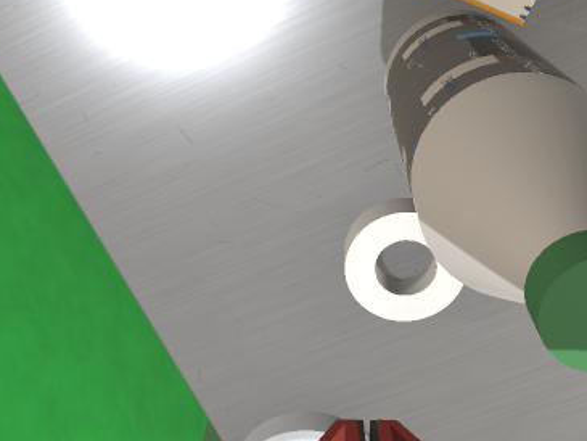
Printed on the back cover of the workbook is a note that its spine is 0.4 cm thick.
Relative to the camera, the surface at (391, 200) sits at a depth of 39.2 cm.
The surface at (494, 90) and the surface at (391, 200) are 17.3 cm apart.
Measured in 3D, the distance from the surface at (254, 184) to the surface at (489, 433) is 20.7 cm.
